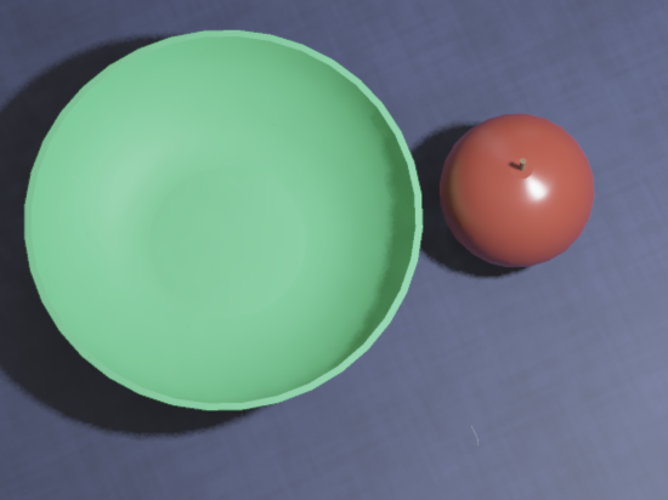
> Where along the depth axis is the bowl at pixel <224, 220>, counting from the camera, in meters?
1.18 metres.
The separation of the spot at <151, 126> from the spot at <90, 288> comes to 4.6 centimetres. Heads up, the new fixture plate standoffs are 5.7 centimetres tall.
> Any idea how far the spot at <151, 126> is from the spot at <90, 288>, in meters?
0.046 metres.
